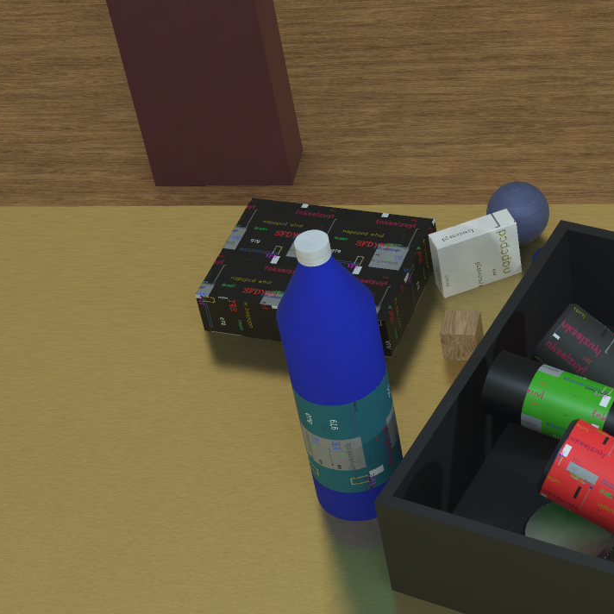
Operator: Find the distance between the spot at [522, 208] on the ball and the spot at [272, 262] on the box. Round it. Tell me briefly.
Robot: That's roughly 27 centimetres.
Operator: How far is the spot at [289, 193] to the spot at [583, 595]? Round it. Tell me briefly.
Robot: Roughly 206 centimetres in a straight line.
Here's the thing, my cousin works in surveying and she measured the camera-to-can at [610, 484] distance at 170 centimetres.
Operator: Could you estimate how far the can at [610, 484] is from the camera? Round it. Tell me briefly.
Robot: 170 centimetres from the camera.
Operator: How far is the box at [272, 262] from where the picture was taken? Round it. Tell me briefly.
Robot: 212 centimetres.
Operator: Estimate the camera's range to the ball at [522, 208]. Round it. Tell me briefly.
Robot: Depth: 211 centimetres.
